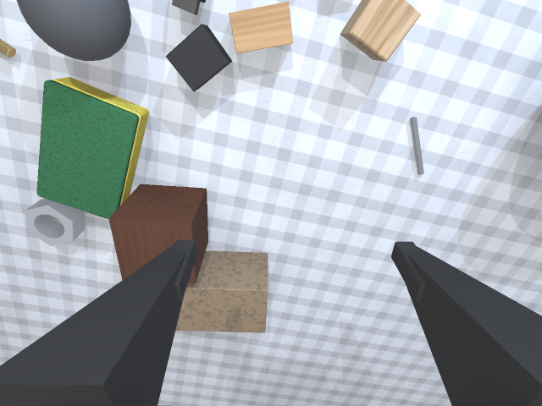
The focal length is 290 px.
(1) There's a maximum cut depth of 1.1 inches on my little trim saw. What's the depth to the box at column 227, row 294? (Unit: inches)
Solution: 10 inches
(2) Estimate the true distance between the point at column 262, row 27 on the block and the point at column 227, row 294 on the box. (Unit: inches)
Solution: 8.1 inches
